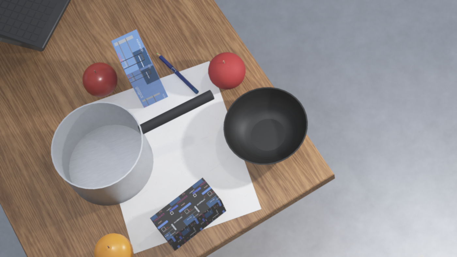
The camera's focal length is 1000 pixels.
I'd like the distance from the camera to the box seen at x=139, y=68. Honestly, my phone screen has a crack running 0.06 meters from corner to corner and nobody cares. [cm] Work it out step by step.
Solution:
Real size ≈ 6.0 cm
Opposite edges: (126, 74), (152, 62)
Apparent size = √((152 - 126)² + (74 - 62)²) = 29 px
Distance from the camera = focal length · real size / apparent size = 1000 · 6.0 / 29 = 206.9 cm
